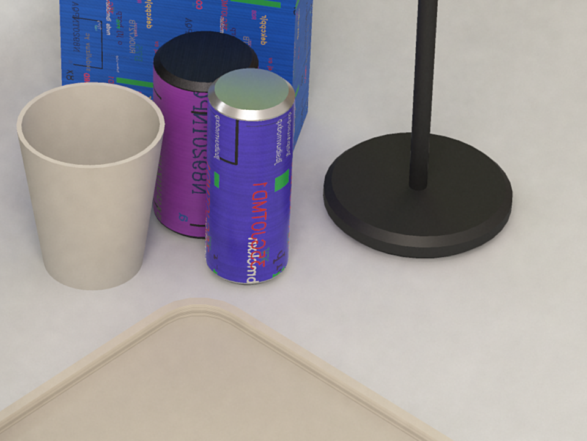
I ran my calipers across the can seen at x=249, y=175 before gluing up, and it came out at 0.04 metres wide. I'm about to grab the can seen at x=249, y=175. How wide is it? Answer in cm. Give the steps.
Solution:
Actual size = 4.0 cm (given)
There's nothing to calculate: the width is 4.0 cm.
